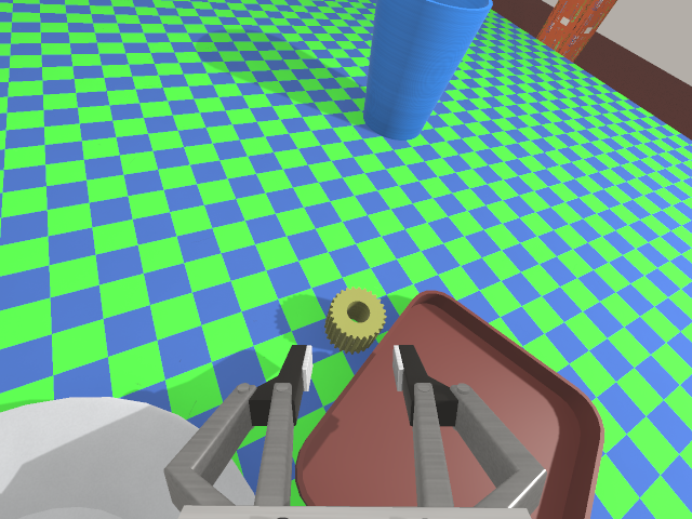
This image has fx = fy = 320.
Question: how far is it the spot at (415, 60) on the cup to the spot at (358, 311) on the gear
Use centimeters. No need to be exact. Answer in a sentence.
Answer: It's about 20 cm.

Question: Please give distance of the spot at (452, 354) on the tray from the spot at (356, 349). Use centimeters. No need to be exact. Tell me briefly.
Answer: Just about 6 cm.

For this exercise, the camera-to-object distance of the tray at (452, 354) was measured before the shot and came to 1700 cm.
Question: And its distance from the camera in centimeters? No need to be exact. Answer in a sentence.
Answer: I think there's been a mix-up: it looks like 19 cm, not 1700 cm.

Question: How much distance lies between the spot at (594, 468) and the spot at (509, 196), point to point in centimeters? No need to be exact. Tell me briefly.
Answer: Just about 21 cm.

